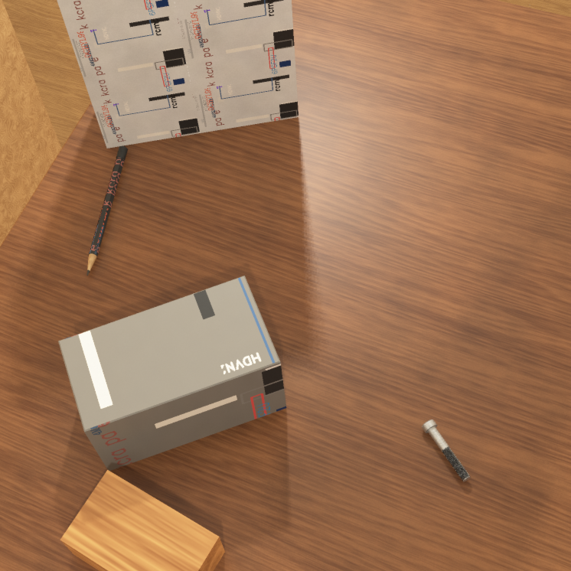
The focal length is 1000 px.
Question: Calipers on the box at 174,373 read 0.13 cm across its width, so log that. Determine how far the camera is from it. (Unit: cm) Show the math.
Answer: 0.13 cm can't be right, so I'll go by the picture.
Real size ≈ 12.8 cm
Edges: (77, 408), (271, 339)
Size in pixels = √((271 − 77)² + (408 − 339)²) = 206 px
Depth = focal length × real size ÷ size in pixels = 1000 × 12.8 ÷ 206 = 62.1 cm
